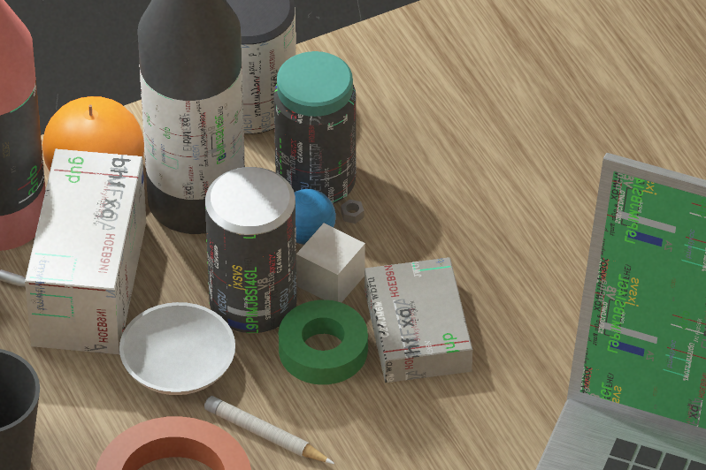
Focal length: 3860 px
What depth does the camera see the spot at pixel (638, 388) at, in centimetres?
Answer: 281 centimeters
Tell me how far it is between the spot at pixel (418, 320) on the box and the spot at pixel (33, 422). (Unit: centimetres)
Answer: 31 centimeters
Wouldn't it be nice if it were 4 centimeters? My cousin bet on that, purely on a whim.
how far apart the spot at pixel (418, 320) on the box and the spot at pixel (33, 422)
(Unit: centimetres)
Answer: 31 centimeters
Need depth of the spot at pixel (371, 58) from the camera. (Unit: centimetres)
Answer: 308 centimeters
